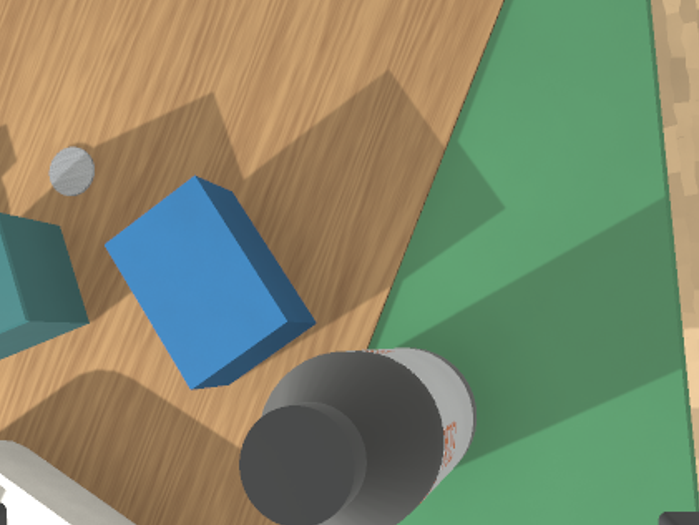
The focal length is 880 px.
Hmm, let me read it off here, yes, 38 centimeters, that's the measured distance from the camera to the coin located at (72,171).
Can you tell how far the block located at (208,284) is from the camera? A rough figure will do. roughly 32 centimeters
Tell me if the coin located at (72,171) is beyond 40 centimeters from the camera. nope
